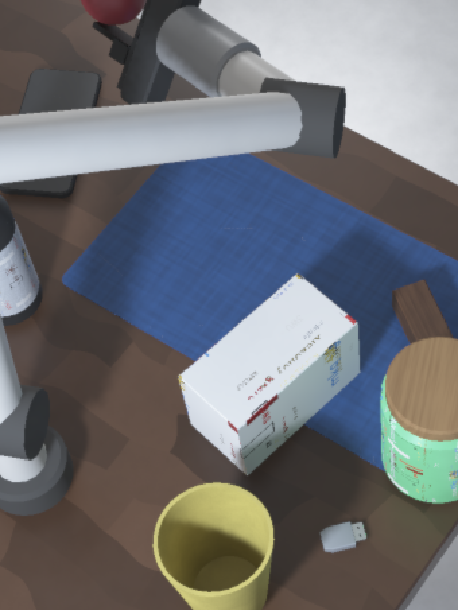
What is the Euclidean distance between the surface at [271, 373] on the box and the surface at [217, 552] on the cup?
14.3 centimetres
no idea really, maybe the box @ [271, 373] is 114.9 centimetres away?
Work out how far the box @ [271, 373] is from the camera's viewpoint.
107 centimetres
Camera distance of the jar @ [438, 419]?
99.2 centimetres
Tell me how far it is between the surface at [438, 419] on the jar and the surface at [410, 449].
3.8 centimetres
